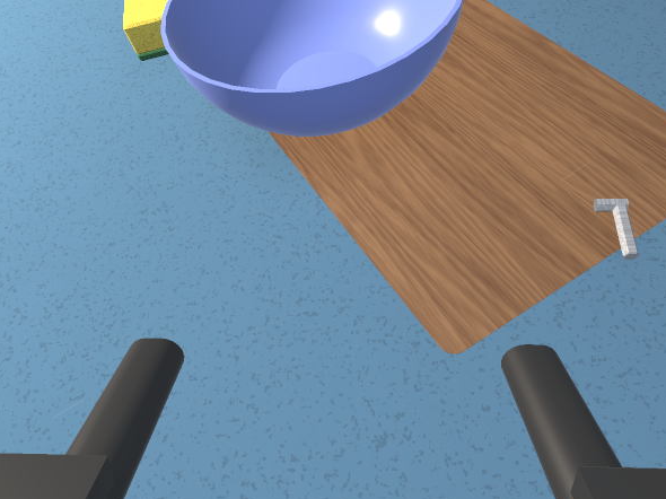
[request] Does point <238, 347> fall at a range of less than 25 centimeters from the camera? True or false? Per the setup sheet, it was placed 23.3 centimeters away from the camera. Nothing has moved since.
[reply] true
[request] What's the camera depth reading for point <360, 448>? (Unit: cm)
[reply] 20.1 centimeters from the camera.
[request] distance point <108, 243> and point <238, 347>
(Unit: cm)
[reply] Straight line: 10.2 centimeters.
